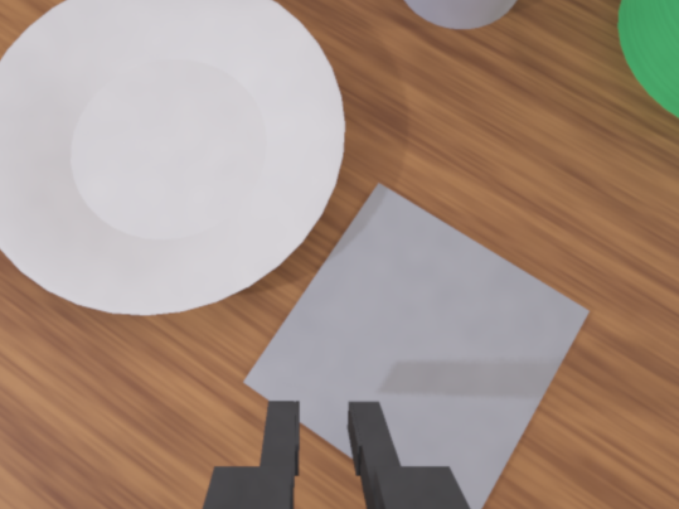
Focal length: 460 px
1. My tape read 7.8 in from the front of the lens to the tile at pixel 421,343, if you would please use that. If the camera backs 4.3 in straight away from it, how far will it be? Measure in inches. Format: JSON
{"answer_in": 12.1}
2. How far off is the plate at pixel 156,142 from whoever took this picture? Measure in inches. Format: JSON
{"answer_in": 8.5}
